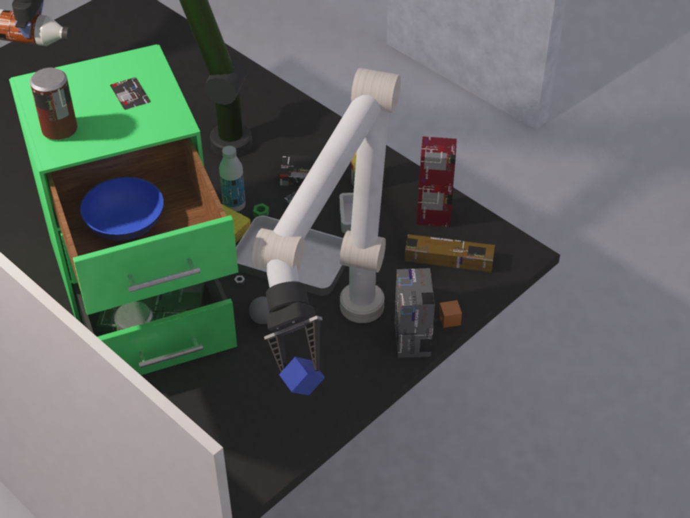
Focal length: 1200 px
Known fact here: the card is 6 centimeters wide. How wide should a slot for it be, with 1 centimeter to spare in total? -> It works out to 7 centimeters.
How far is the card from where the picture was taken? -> It's 255 centimeters away.
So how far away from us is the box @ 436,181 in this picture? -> That's 287 centimeters.
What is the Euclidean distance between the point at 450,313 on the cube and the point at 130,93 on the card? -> Straight line: 87 centimeters.
